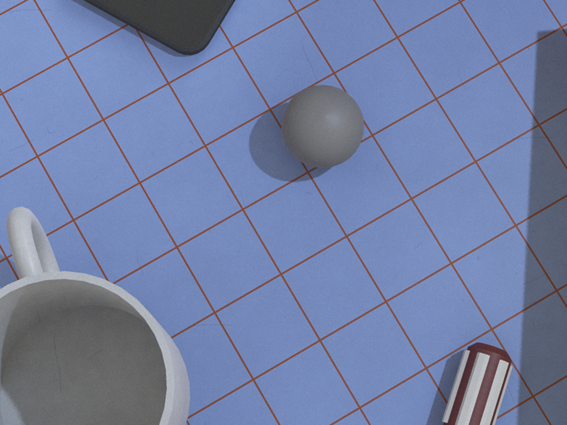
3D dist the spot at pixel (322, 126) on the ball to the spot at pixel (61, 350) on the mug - 15.5cm.
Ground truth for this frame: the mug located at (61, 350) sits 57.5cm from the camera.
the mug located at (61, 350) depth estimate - 57.5cm.
